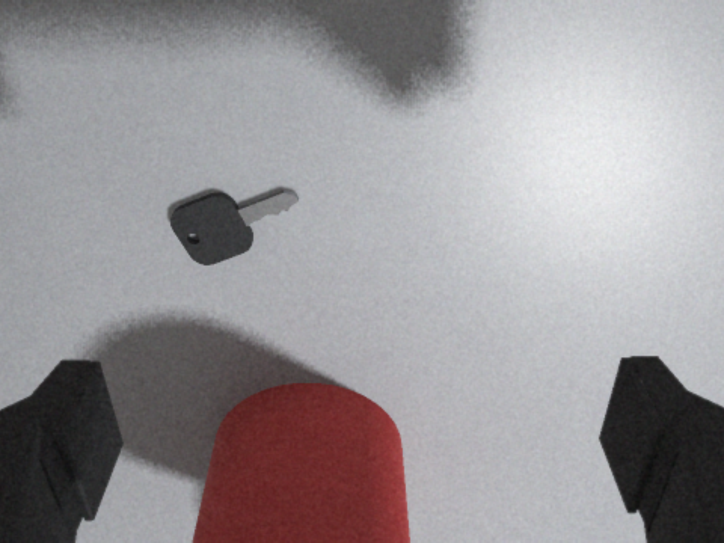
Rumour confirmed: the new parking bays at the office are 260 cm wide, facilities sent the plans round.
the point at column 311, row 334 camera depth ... 24 cm
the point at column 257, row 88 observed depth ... 19 cm
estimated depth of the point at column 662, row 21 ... 18 cm
